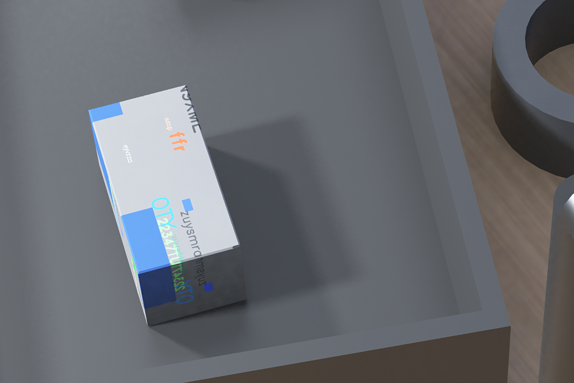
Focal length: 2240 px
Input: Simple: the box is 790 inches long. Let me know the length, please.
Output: Roughly 4.5 inches. The 790 inches figure must have the wrong number or unit.
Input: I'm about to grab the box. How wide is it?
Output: 2.1 inches
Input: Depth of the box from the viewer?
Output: 42.8 inches
